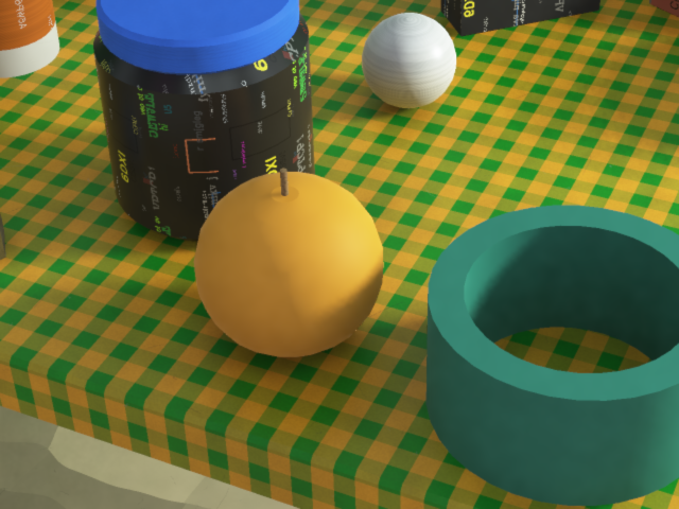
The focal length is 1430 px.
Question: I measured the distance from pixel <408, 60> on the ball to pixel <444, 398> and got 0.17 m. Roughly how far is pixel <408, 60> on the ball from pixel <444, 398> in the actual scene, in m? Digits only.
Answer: 0.17

